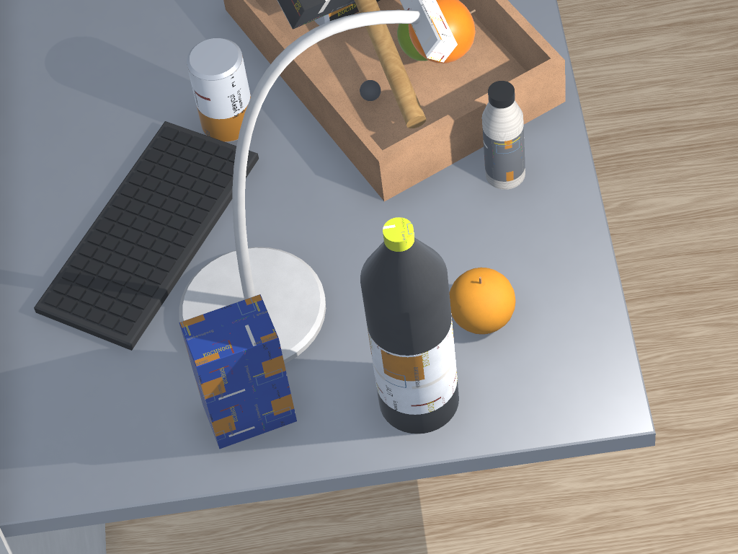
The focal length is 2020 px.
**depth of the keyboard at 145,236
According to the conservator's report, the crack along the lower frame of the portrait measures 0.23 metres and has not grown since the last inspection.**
Approx. 2.35 metres

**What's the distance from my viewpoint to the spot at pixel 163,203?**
Approx. 2.39 metres

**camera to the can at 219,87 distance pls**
Approx. 2.36 metres

